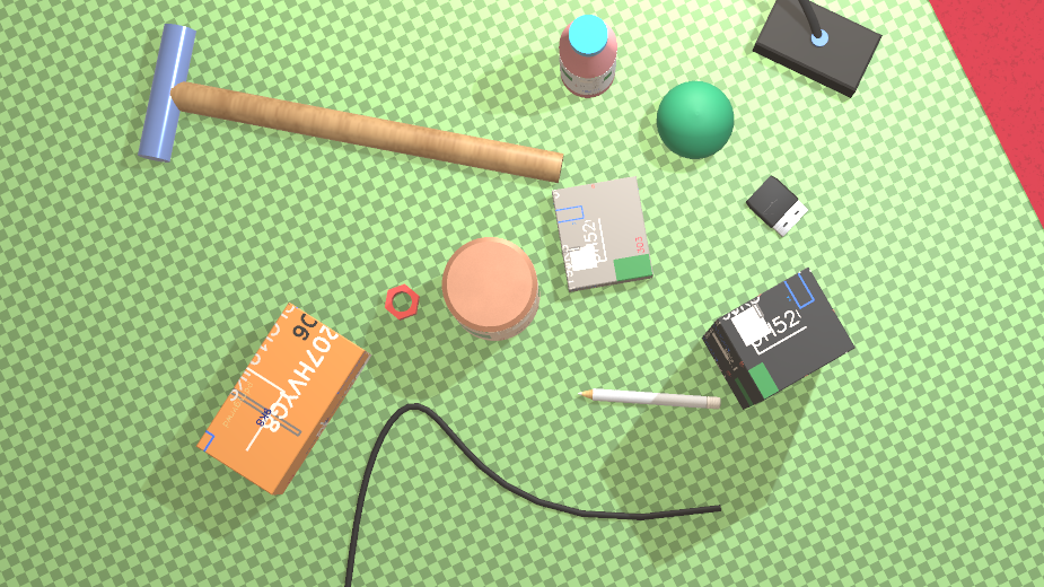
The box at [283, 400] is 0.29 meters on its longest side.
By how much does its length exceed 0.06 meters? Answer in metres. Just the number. 0.23
